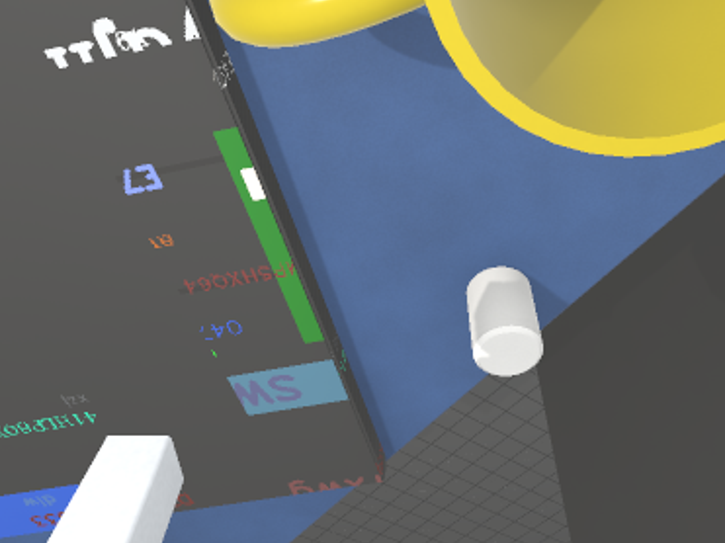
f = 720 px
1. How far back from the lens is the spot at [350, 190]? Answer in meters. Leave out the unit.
0.201
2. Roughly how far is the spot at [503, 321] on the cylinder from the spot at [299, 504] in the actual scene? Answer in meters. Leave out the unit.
0.146
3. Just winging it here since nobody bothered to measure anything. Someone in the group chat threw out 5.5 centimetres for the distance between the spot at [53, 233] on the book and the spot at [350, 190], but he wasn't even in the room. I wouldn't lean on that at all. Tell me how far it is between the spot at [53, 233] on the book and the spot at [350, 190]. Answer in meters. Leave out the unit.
0.08
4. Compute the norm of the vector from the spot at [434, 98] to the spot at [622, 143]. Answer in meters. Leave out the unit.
0.086
